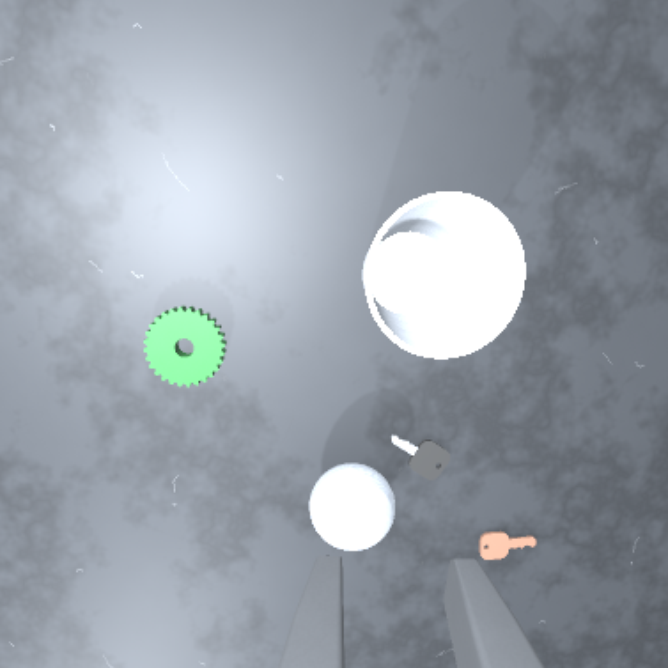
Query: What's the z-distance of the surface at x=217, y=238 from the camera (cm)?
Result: ~36.3 cm
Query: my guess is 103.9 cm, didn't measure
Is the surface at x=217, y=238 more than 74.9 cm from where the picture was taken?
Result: no
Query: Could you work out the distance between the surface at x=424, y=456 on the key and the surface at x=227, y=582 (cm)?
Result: ~16.8 cm
